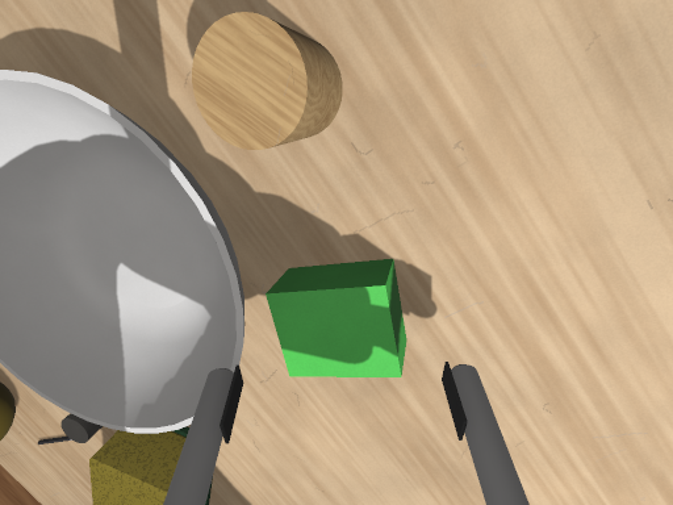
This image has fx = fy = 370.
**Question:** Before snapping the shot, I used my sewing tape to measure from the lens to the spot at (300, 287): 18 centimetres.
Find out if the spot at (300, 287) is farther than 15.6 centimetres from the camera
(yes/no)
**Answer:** yes

